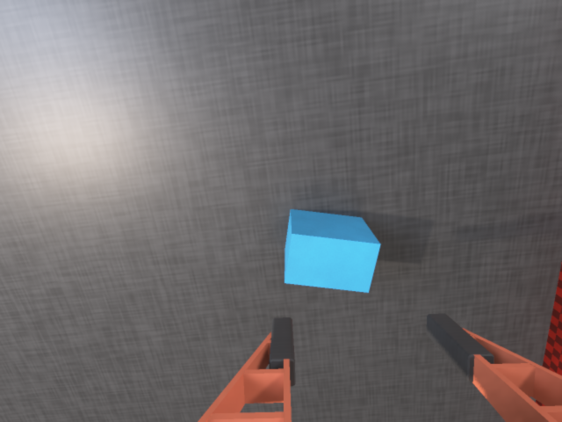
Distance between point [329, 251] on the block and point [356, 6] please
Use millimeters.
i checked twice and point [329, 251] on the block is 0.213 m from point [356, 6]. 213 millimeters
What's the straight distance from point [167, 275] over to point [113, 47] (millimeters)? Around 236 millimeters
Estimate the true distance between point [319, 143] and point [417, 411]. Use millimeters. Around 385 millimeters
